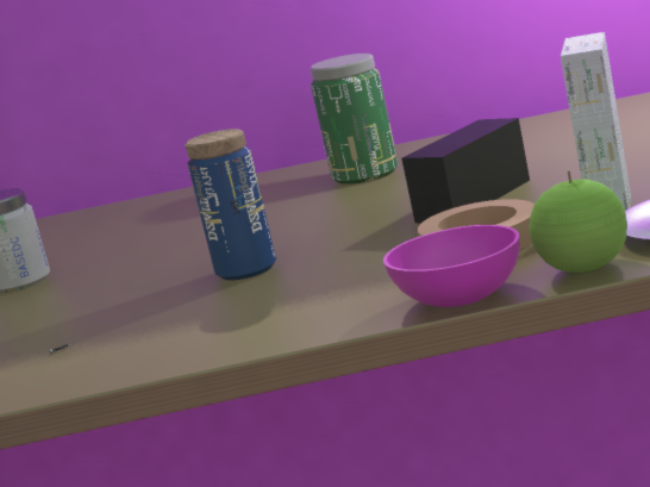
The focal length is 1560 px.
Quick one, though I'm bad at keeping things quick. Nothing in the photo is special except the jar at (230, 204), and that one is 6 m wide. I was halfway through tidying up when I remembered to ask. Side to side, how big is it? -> That 6 m doesn't fit this picture. I'd estimate 6 cm.
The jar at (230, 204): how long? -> 14 cm
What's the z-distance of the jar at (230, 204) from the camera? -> 148 cm
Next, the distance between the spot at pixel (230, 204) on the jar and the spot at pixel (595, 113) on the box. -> 36 cm
